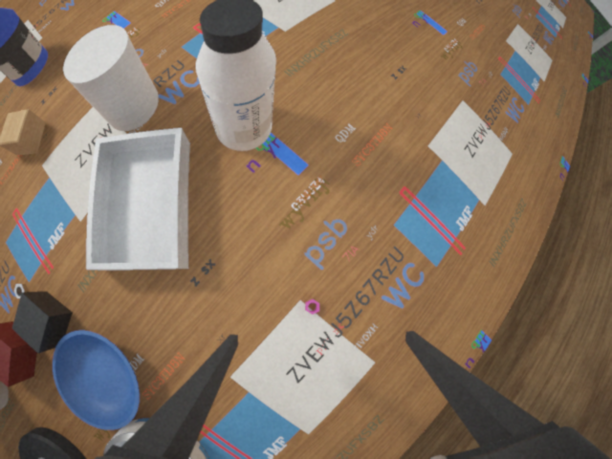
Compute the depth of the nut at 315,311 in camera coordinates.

approximately 21.3 cm

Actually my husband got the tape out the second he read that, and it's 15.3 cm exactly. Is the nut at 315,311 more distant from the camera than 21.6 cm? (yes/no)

no

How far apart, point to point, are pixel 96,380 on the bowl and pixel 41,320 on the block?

approximately 4.7 cm

